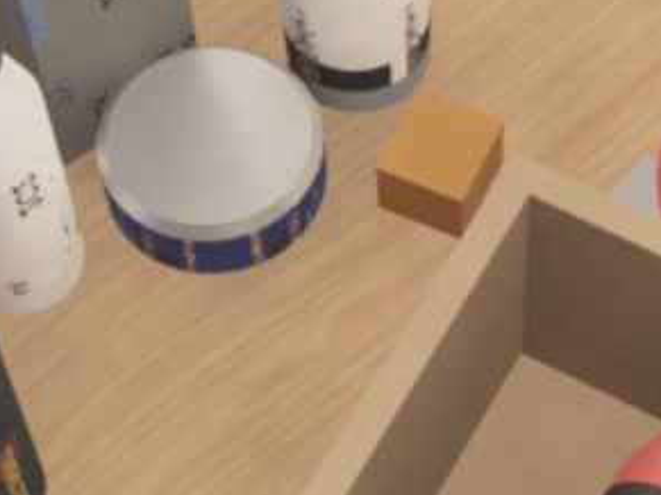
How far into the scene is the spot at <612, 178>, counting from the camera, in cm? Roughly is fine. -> 95cm.
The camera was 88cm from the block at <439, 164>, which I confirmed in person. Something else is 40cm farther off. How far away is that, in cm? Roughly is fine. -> 128cm.
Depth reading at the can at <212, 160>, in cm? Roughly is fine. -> 88cm.
